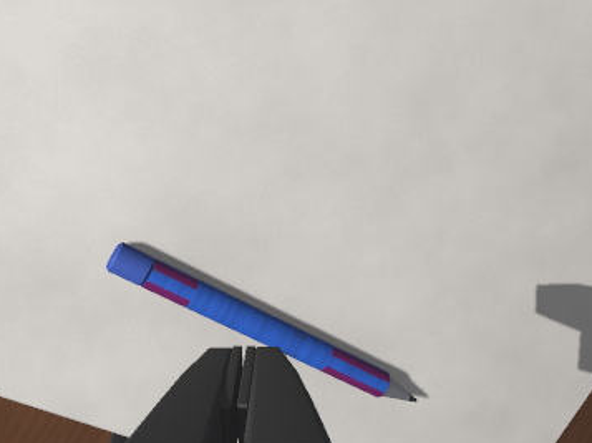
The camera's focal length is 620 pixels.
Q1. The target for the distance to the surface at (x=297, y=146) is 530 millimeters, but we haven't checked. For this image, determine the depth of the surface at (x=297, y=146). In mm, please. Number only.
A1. 219

